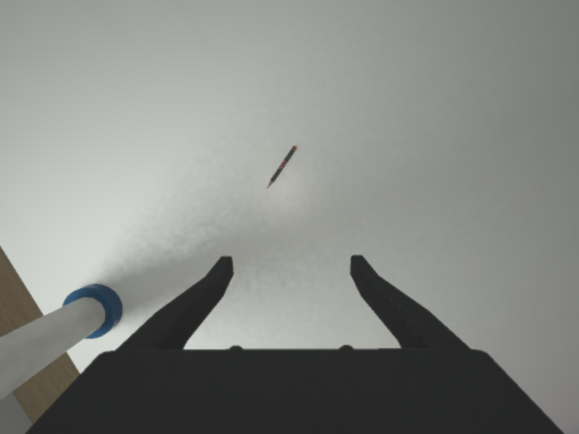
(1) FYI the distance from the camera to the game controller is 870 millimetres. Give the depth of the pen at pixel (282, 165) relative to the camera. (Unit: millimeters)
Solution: Measured from the camera, the pen at pixel (282, 165) is 374 millimetres away.
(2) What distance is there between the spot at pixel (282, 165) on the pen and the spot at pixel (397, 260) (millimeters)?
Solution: Between the spot at pixel (282, 165) on the pen and the spot at pixel (397, 260), the distance is 264 millimetres.
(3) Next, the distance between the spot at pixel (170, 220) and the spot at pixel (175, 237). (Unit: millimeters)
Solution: From the spot at pixel (170, 220) to the spot at pixel (175, 237) it is 31 millimetres.
